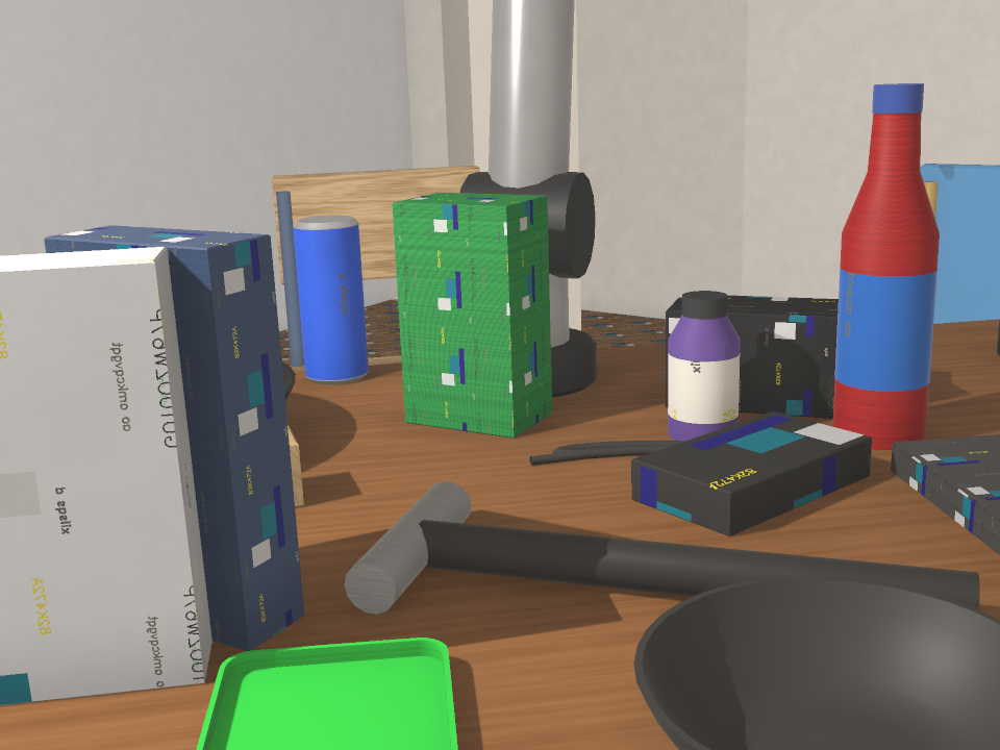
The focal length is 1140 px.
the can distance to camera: 92 cm
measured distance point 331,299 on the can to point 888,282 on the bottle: 43 cm
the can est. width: 5 cm
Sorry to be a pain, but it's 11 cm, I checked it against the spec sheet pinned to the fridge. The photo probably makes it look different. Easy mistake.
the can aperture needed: 11 cm
